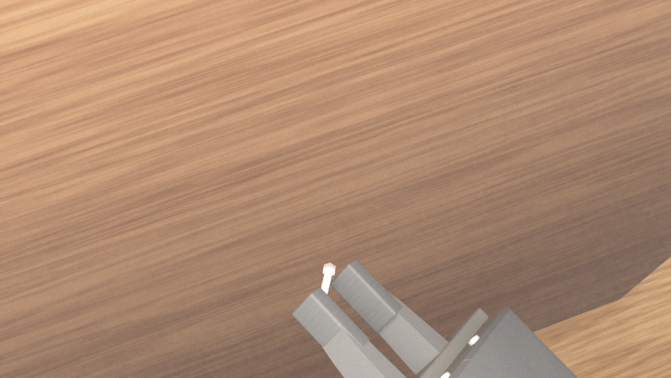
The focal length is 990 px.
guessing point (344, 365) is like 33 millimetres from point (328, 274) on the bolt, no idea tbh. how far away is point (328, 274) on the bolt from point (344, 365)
~41 millimetres

